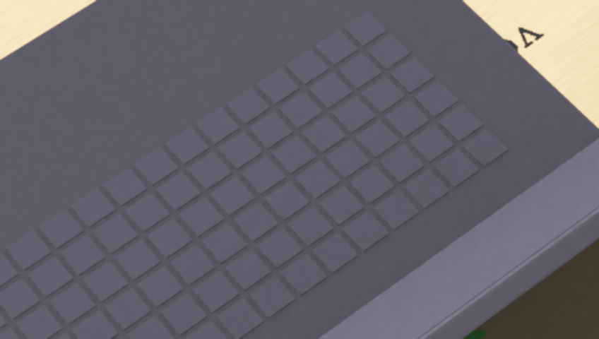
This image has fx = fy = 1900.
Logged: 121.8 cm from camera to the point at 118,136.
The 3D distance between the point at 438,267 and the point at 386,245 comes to 8.5 cm.
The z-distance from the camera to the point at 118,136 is 121.8 cm.
